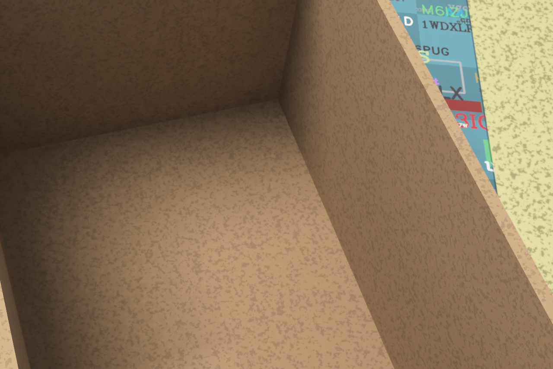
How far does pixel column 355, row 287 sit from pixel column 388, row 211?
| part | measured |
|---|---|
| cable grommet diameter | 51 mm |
80 mm

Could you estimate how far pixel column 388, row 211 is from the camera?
453 mm

